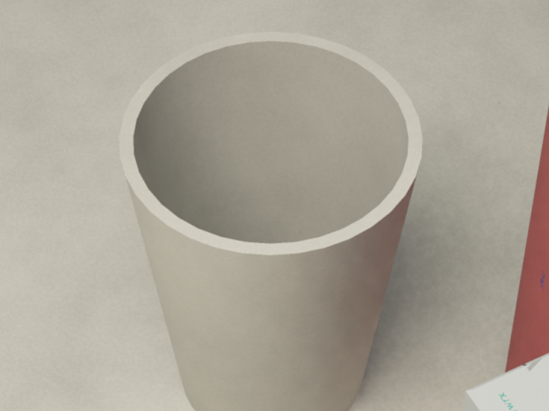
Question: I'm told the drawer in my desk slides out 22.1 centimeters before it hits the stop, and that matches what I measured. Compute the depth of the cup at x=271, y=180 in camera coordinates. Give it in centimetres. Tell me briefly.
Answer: Around 44.2 centimeters.

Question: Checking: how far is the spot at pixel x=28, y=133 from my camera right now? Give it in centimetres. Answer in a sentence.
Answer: That's 51.2 centimeters.

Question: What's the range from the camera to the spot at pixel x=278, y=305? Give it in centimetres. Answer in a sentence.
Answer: That's 38.9 centimeters.

